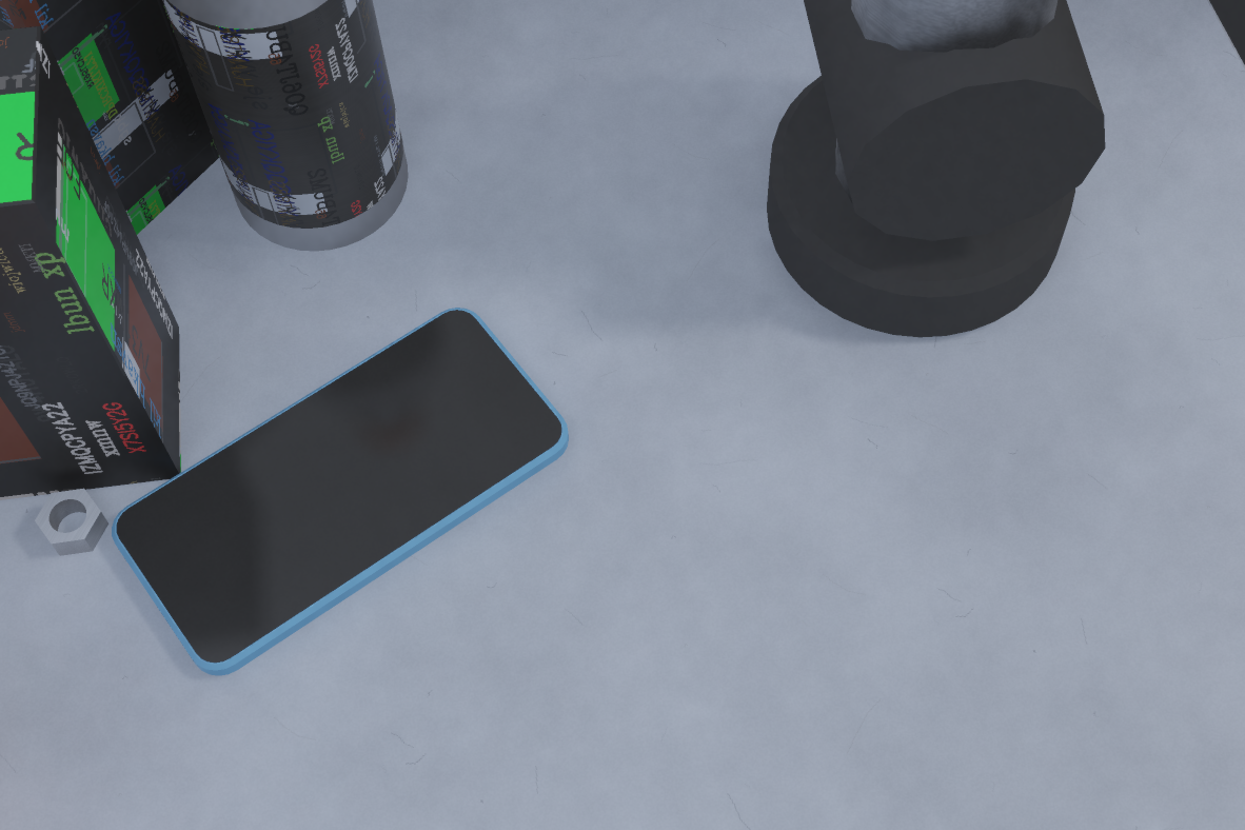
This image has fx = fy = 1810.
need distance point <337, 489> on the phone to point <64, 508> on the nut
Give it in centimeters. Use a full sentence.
A string stretched from point <337, 489> on the phone to point <64, 508> on the nut would measure 9.4 centimetres.
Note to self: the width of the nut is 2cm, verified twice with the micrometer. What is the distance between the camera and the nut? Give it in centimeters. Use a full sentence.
The nut is at a depth of 66.1 centimetres.
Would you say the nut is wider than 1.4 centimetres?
yes
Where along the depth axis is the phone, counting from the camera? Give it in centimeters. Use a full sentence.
The depth at the phone is 66.1 centimetres.
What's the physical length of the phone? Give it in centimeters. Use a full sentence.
The overall length of the phone works out to 15.7 centimetres.
